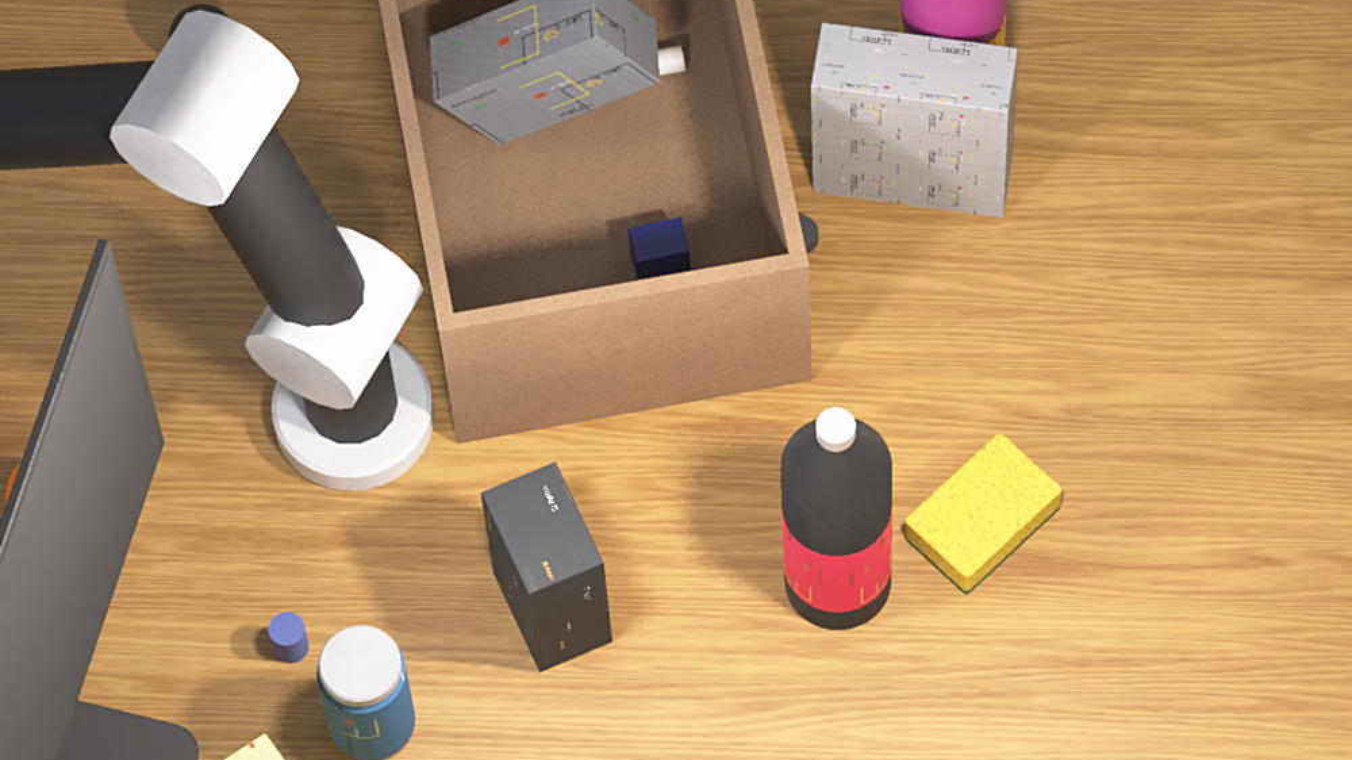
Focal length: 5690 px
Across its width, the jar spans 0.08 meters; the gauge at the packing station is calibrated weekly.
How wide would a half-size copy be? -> That would be 0.04 meters.
